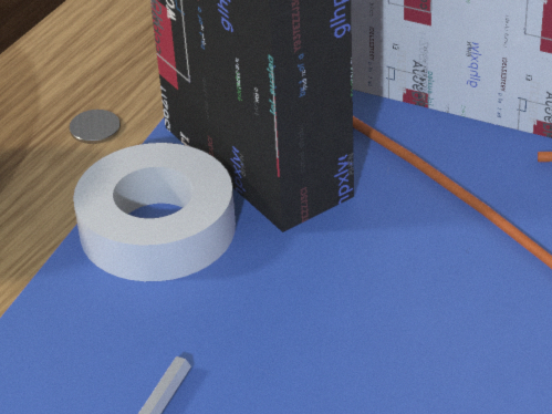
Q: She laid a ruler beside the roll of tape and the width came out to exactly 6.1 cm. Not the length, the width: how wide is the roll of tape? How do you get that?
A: Real span = 6.1 cm (given)
There's nothing to calculate: the width is 6.1 cm.
